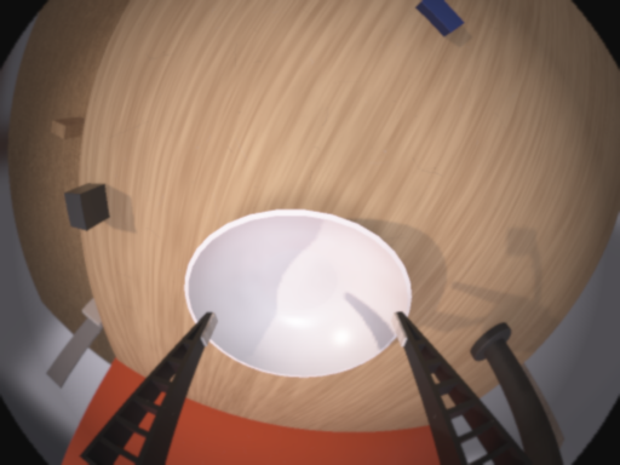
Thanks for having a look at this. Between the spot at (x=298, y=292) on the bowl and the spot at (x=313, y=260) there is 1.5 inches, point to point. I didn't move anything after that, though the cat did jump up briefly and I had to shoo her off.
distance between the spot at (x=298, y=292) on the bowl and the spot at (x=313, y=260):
1.5 inches.
